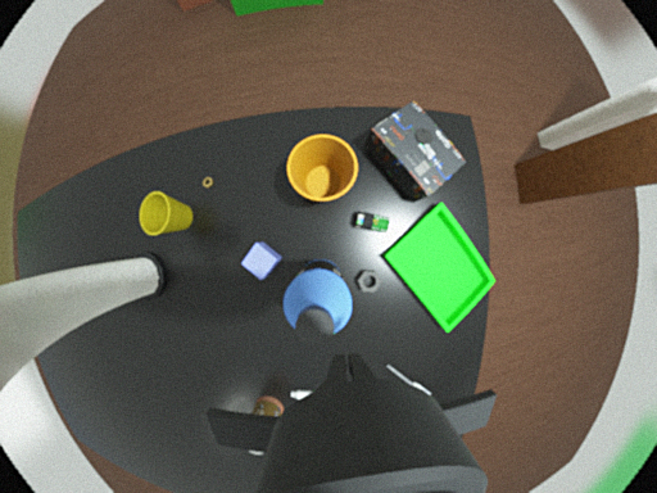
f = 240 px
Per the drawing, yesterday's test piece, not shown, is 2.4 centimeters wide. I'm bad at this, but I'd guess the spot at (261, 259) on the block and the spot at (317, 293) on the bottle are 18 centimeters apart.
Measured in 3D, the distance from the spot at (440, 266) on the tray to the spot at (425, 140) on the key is 20.9 centimeters.
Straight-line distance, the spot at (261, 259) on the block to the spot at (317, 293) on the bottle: 16.1 centimeters.
